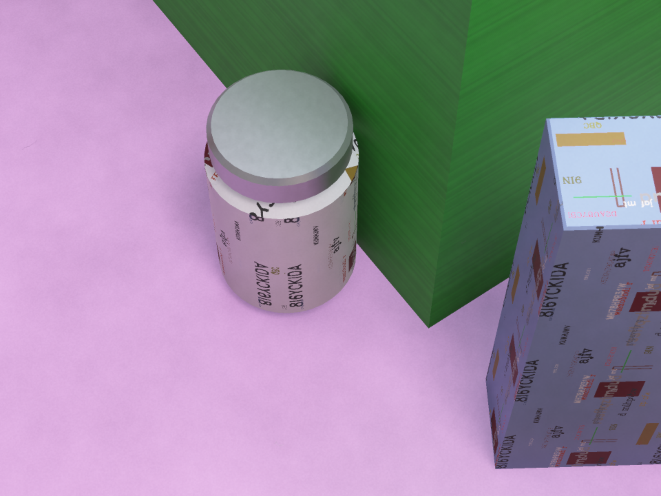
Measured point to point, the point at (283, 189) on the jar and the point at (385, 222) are 7 centimeters apart.
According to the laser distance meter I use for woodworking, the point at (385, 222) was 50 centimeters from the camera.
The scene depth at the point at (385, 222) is 50 centimeters.
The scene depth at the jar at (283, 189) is 44 centimeters.
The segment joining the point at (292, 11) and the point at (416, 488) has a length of 19 centimeters.
